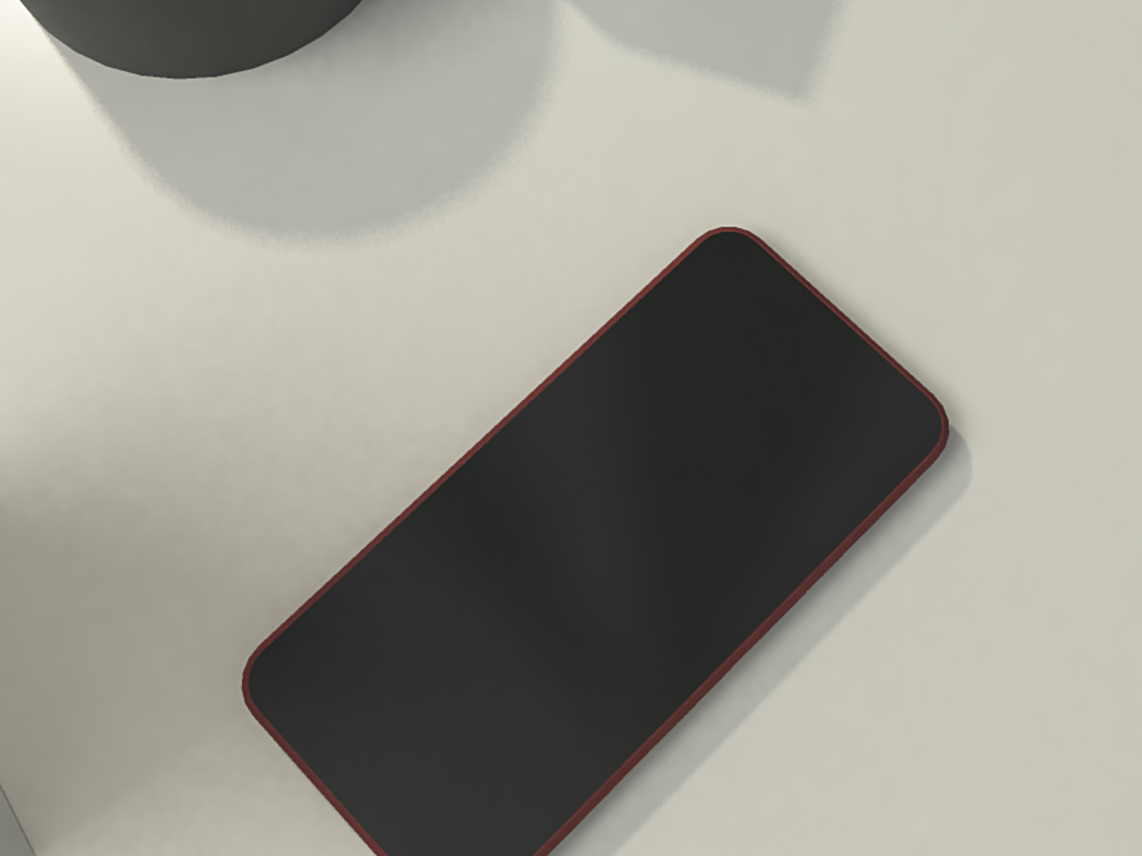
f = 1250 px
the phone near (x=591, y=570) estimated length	154 millimetres.
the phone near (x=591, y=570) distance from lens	270 millimetres.
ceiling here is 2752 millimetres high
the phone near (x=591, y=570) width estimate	74 millimetres.
